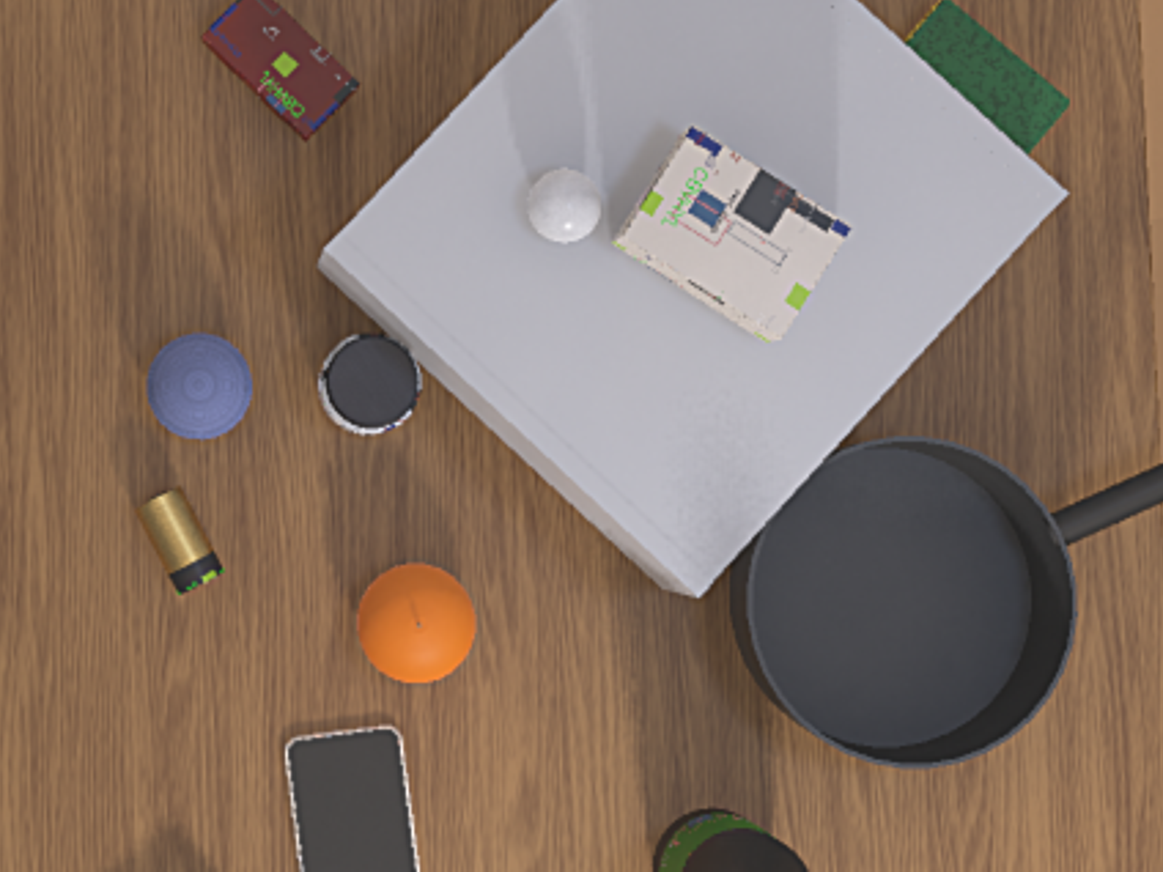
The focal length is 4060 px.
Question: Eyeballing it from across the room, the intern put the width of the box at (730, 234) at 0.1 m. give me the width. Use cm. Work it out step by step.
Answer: Depth ≈ 233.4 cm
Opposite edges: (652, 184), (814, 287)
Apparent span = √((814 − 652)² + (287 − 184)²) = 192 px
Real span = depth × apparent span / focal length = 233.4 × 192 / 4060 = 11.0 cm
